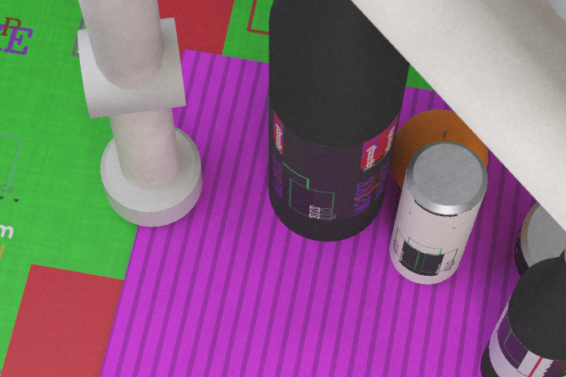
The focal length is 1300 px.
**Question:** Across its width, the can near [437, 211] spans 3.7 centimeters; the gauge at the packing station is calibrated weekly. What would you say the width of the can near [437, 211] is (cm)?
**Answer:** 3.7 centimeters

